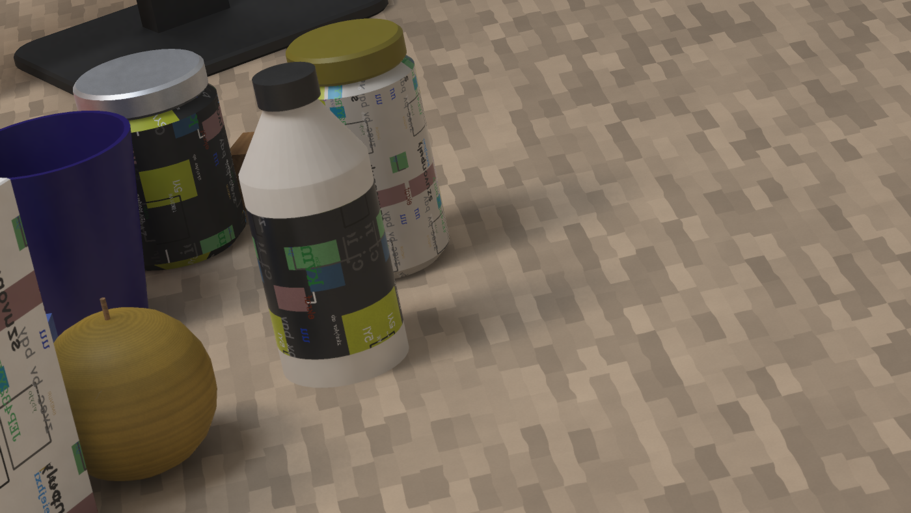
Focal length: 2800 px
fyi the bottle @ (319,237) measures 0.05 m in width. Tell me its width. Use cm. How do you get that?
True span ≈ 5.0 cm (as stated)
There's nothing to calculate: the width is 5.0 cm.
